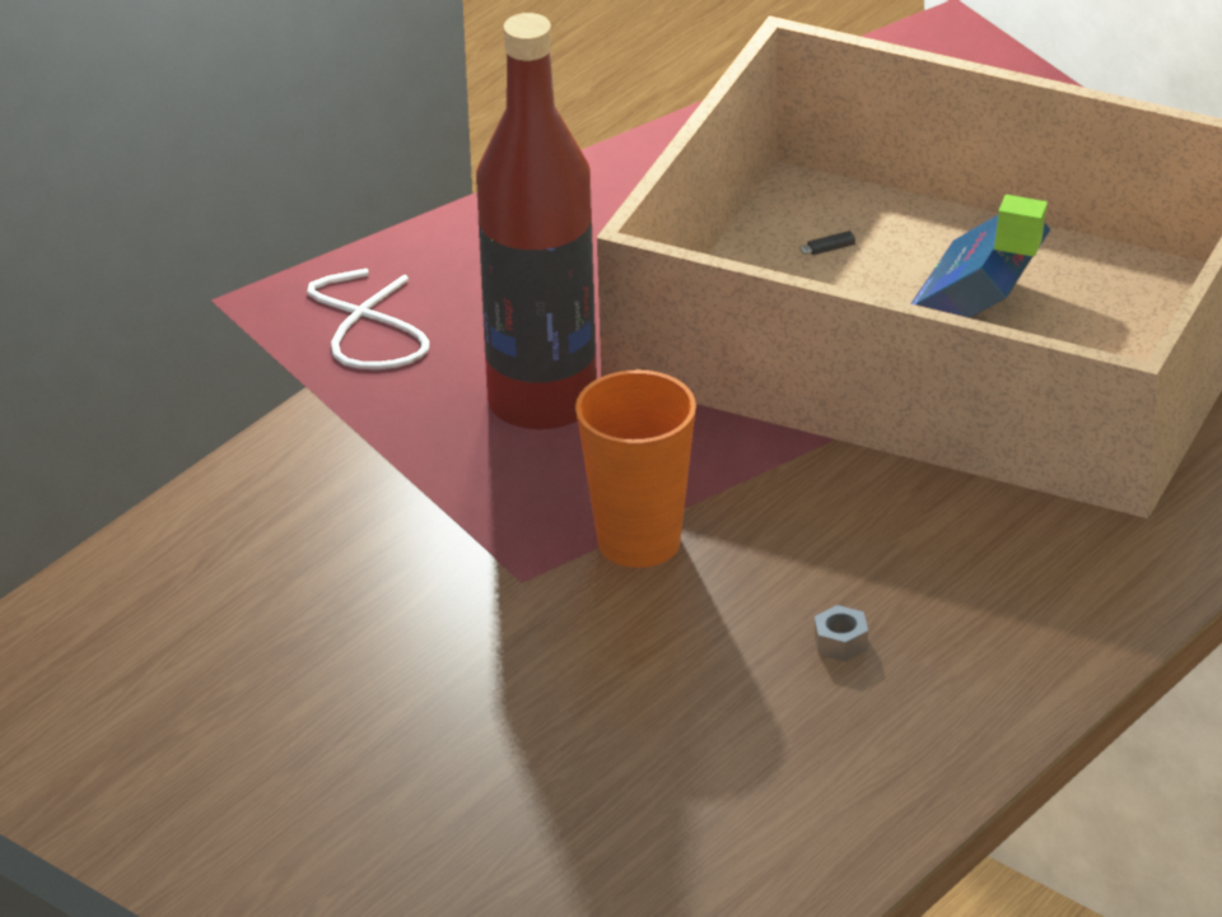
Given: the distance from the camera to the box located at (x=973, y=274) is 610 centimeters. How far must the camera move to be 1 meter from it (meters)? 5.1 meters
